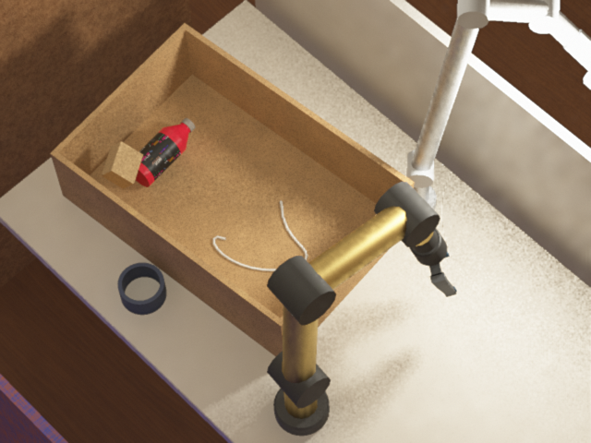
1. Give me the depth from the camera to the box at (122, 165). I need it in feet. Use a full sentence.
Measured from the camera, the box at (122, 165) is 12.3 ft away.
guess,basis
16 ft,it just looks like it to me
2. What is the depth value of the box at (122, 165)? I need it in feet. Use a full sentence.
In camera coordinates, the box at (122, 165) has a depth of 12.3 ft.
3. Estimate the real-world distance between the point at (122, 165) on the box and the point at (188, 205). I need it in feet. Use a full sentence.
Between the point at (122, 165) on the box and the point at (188, 205), the distance is 0.6 ft.
